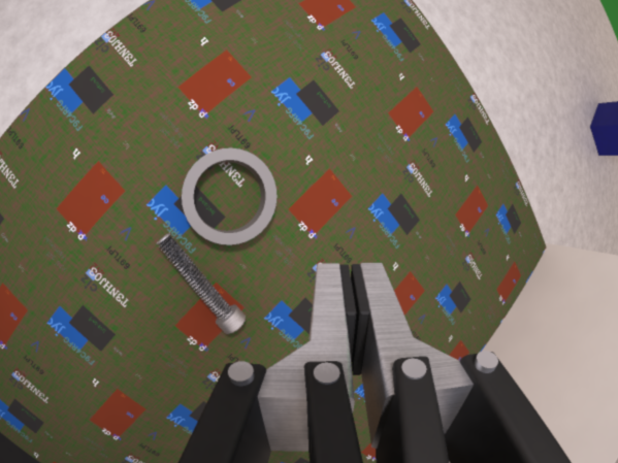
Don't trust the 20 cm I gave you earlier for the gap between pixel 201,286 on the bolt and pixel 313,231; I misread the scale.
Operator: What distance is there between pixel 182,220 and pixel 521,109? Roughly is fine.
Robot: The straight-line distance between pixel 182,220 and pixel 521,109 is 189 cm.
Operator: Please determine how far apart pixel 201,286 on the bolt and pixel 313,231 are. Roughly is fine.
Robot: The Euclidean distance from pixel 201,286 on the bolt to pixel 313,231 measures 15 cm.
